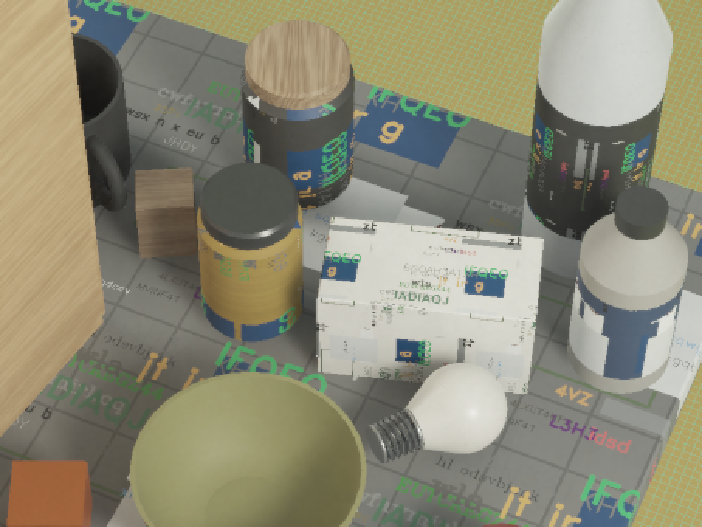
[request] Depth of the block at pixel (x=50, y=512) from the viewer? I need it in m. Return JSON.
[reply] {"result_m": 1.39}
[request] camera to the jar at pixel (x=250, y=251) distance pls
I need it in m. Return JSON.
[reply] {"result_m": 1.44}
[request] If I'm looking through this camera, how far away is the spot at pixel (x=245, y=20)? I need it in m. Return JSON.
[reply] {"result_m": 2.63}
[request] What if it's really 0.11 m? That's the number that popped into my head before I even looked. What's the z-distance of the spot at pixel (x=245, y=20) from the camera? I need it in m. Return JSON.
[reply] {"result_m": 2.63}
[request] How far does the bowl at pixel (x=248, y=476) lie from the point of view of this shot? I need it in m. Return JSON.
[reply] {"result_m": 1.45}
